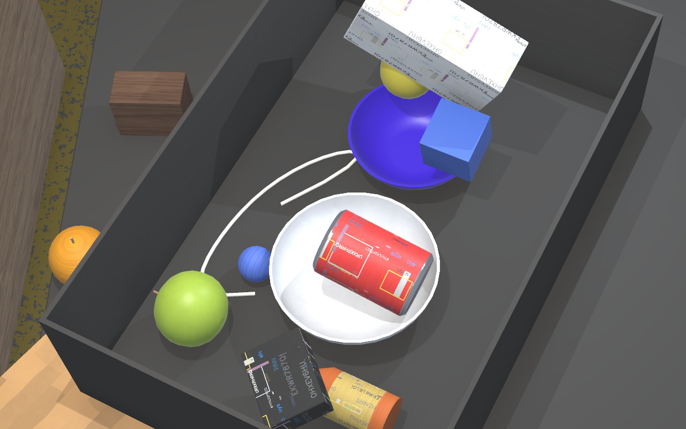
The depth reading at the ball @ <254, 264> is 1.39 m.
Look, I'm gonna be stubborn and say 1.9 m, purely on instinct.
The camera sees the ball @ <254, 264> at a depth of 1.39 m.
